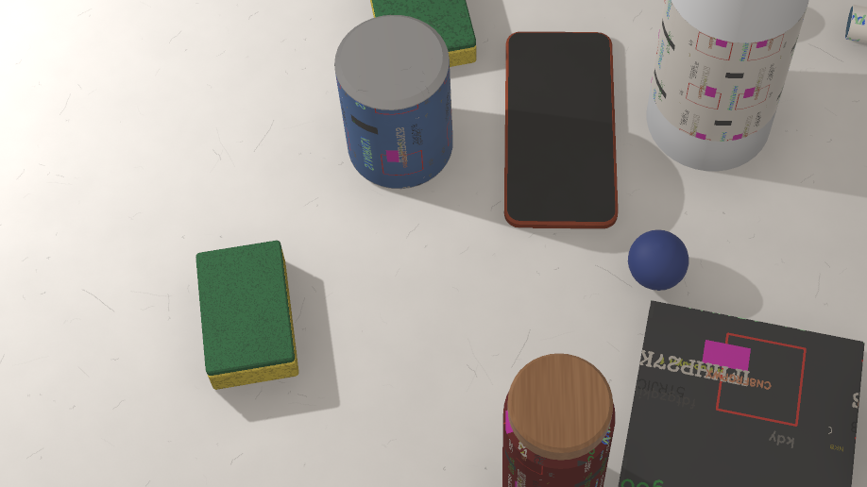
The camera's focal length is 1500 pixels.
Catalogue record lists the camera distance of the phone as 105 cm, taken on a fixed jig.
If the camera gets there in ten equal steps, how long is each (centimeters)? 10.5
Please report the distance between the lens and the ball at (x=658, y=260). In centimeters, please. 96.3
